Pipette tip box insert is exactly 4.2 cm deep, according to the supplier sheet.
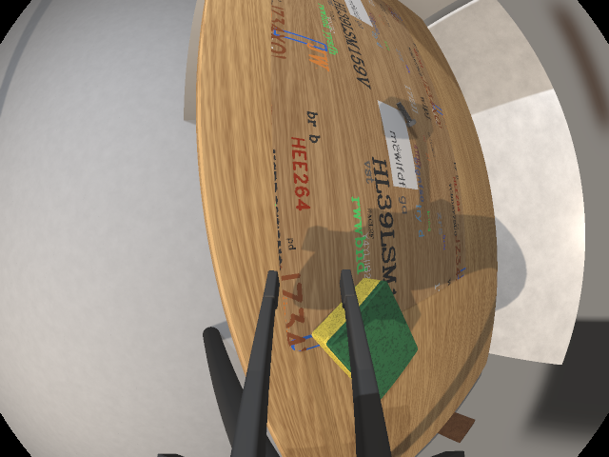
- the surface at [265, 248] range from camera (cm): 15.2
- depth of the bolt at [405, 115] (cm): 24
